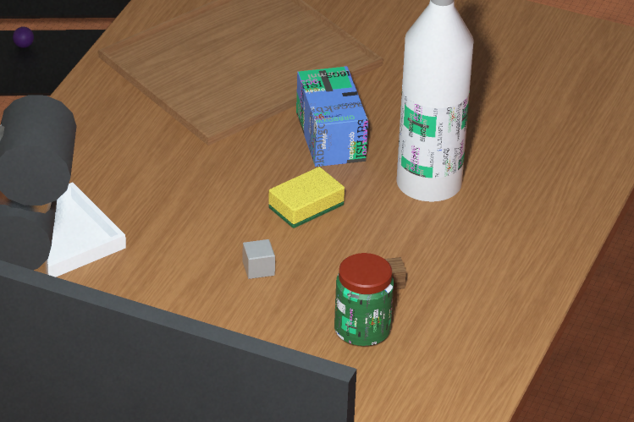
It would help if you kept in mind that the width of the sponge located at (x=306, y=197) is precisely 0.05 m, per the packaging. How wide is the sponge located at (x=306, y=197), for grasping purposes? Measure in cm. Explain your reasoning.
Physical span = 5.0 cm (your figure)
Answer: 5.0 cm
